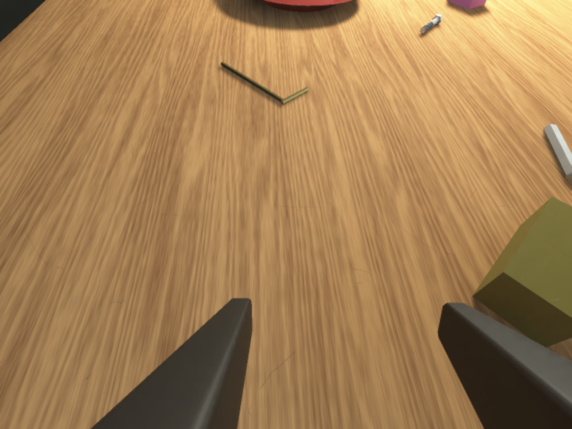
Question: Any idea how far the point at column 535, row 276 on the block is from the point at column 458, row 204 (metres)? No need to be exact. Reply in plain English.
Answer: A straight line from the point at column 535, row 276 on the block to the point at column 458, row 204 would be 0.07 m long.

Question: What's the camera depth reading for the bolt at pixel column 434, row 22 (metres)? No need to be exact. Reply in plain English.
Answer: The bolt at pixel column 434, row 22 is at a depth of 0.36 m.

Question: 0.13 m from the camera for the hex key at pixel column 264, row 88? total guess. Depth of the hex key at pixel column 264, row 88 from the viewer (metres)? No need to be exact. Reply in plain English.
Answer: The camera depth at the hex key at pixel column 264, row 88 is 0.26 m.

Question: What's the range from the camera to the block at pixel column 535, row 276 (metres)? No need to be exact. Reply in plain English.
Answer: Relative to the camera, the block at pixel column 535, row 276 sits at a depth of 0.14 m.

